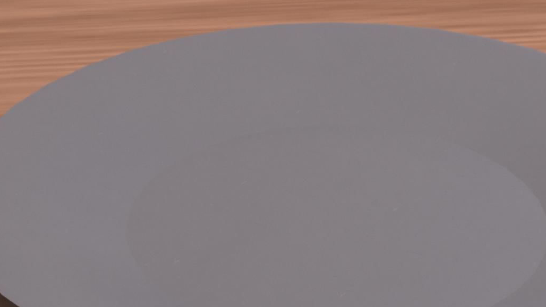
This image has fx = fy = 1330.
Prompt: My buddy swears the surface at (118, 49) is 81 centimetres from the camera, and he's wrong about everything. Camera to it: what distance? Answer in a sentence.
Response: The surface at (118, 49) sits about 53.2 centimetres away.

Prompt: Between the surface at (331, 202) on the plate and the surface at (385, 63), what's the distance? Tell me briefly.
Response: 8.5 centimetres

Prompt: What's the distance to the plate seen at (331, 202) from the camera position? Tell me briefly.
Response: Looks like 41.1 centimetres.

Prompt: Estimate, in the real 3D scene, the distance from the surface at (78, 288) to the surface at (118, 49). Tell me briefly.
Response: Somewhere around 19.7 centimetres.

